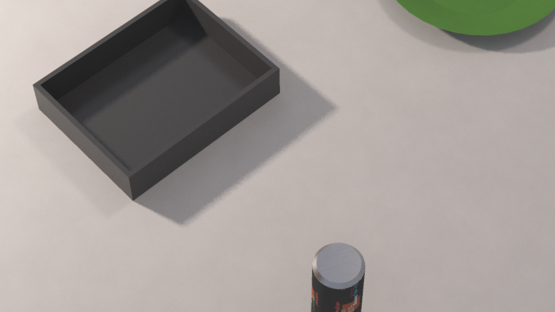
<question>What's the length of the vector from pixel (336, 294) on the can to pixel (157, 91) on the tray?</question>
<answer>0.42 m</answer>
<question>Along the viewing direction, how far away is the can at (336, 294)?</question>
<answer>1.28 m</answer>
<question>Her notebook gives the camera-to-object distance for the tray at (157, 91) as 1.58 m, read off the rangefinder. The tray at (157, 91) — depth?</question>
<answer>1.58 m</answer>
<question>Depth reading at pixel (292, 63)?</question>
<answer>1.61 m</answer>
